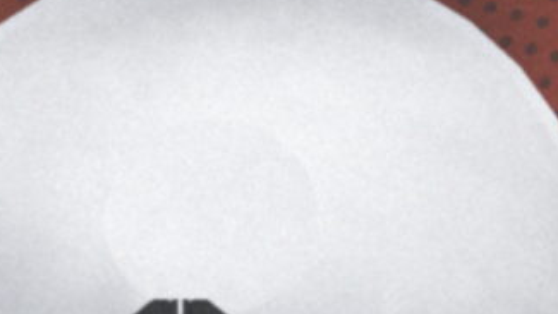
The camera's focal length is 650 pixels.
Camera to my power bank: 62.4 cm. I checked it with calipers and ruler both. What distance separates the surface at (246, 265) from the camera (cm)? 25
